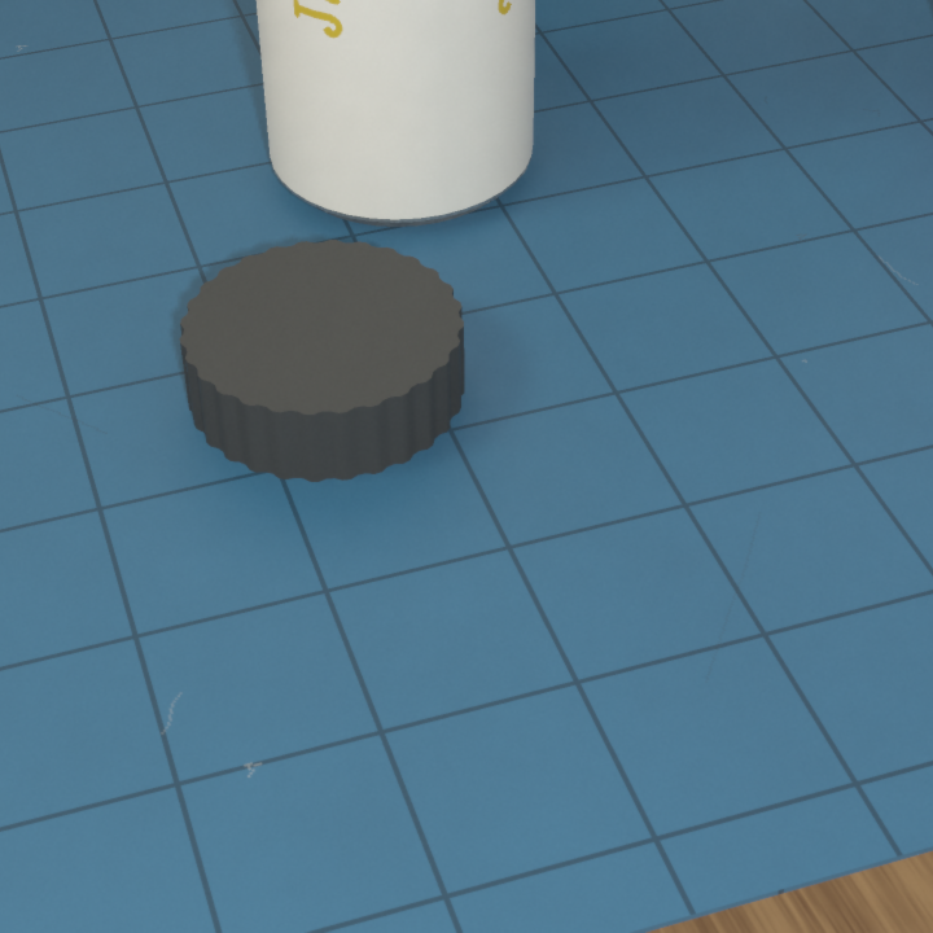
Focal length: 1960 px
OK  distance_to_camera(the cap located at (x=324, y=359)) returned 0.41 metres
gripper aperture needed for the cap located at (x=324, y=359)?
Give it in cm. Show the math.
Depth = 41.0 cm (your figure)
Endpoints: (184, 367), (462, 353)
Apparent size = √((462 - 184)² + (367 - 353)²) = 278 px
Physical size = depth × apparent size / focal length = 41.0 × 278 / 1960 = 5.8 cm
